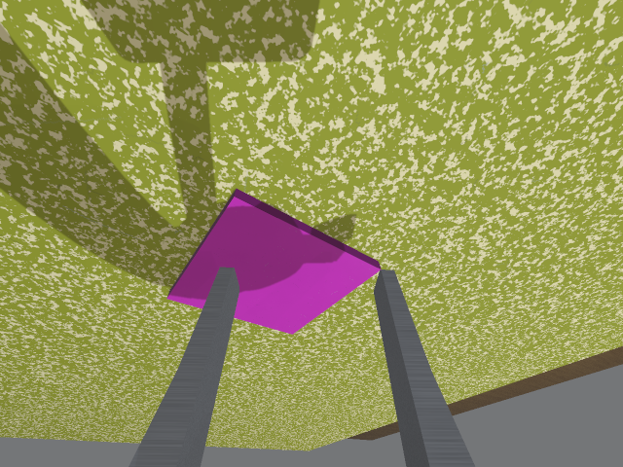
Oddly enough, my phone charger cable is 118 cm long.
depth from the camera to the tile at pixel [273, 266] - 16 cm
